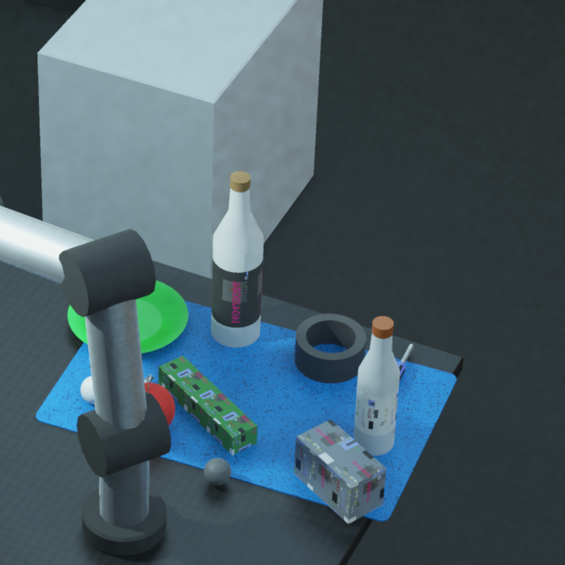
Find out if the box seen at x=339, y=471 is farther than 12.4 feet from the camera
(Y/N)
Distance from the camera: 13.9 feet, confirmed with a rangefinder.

Y

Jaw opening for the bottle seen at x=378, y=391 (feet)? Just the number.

0.2

